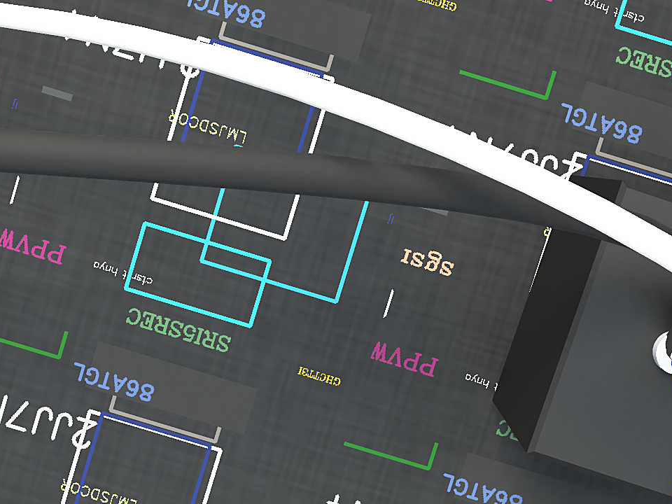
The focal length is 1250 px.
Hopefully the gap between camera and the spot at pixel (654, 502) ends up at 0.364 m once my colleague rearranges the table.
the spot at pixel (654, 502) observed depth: 0.567 m.
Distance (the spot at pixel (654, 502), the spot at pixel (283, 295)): 0.193 m.
